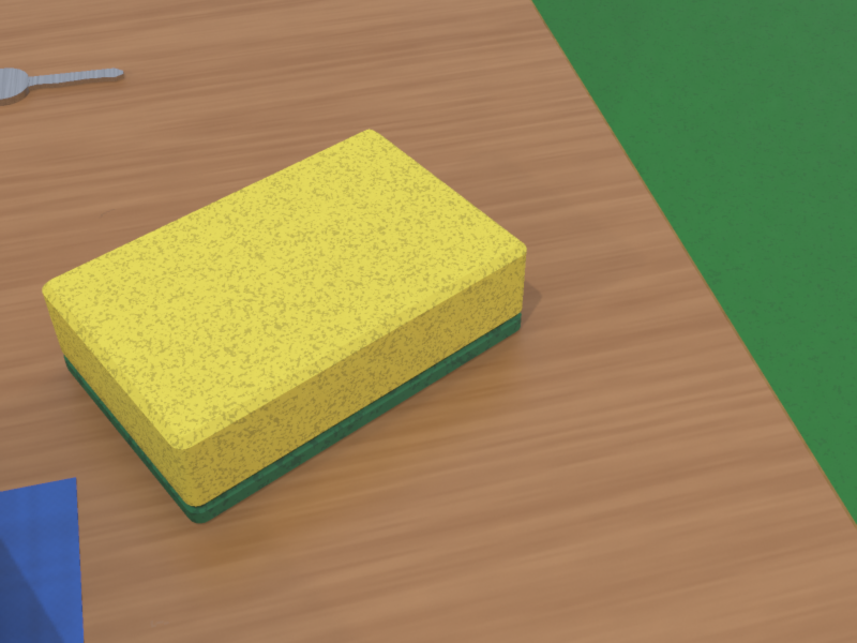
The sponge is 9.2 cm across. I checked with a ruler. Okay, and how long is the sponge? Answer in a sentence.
The longest visible dimension of the sponge is 13.8 cm.
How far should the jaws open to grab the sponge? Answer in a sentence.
The width across the sponge works out to 9.2 cm.
